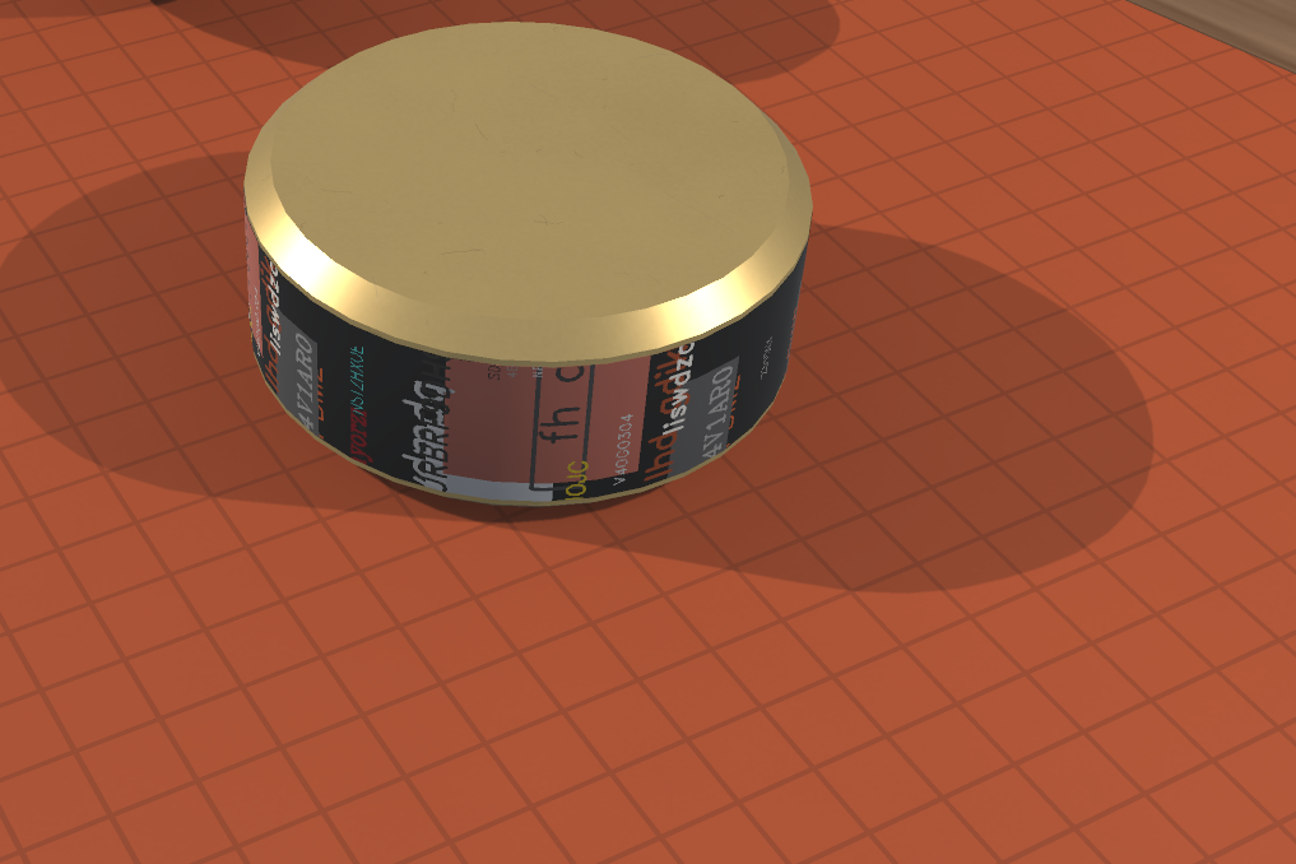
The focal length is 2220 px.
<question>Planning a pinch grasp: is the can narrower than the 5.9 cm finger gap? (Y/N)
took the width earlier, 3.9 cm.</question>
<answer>Y</answer>
